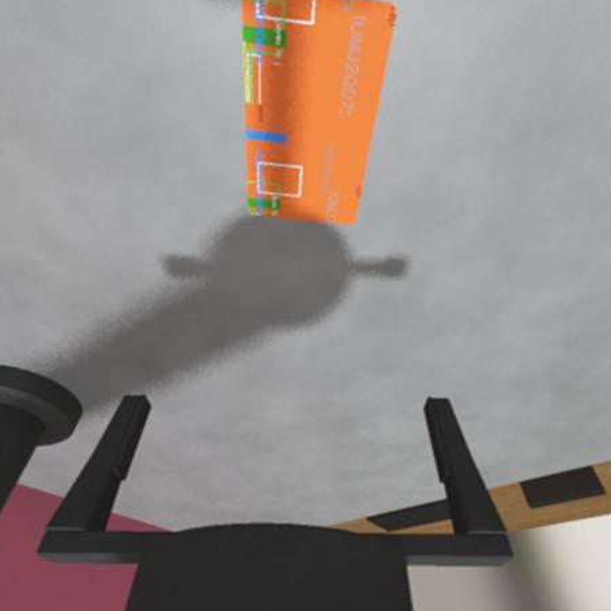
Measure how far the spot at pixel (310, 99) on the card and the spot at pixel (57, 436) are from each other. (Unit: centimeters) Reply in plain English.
Looks like 31.9 cm.

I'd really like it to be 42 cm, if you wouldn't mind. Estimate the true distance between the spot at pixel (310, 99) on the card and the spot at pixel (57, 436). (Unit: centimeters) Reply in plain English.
About 31.9 cm, straight-line.

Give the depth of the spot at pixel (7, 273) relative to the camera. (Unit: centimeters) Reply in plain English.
Its depth is about 21.8 cm.

